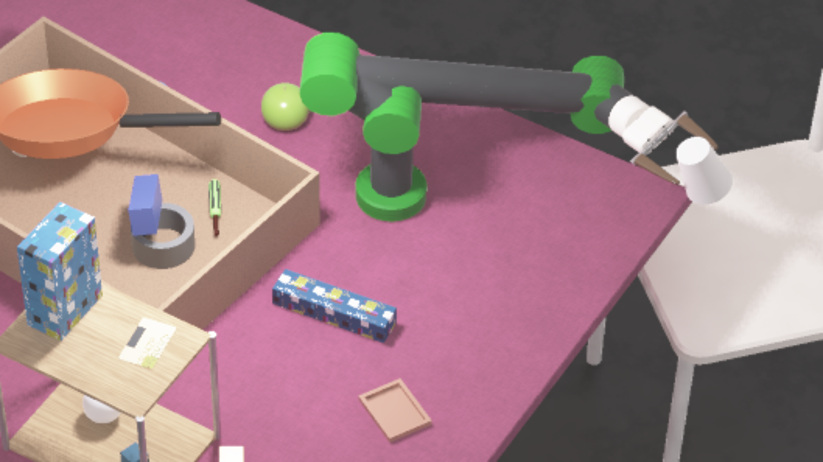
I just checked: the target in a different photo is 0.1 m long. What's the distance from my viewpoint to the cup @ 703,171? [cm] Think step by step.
True size ≈ 10.9 cm
Opposite edges: (686, 140), (716, 199)
Apparent size = √((716 − 686)² + (199 − 140)²) = 66 px
Focal length ≈ 2590 px
Depth = focal length × true size ÷ apparent size = 2590 × 10.9 ÷ 66 = 427.7 cm
